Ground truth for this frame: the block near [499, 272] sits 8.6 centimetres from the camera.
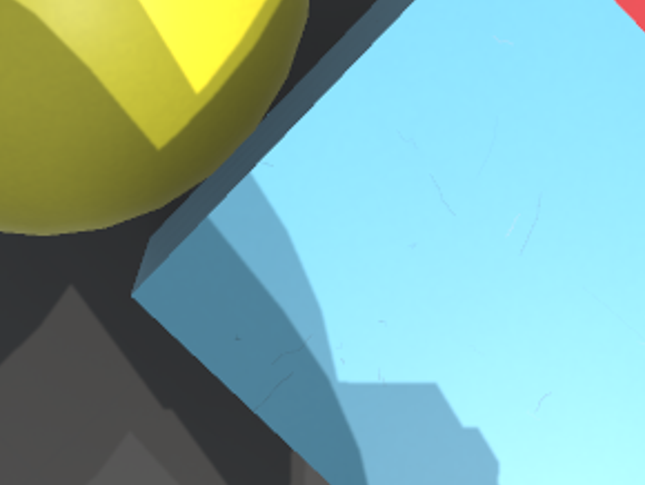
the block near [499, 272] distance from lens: 8.6 centimetres
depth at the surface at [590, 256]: 8.7 centimetres
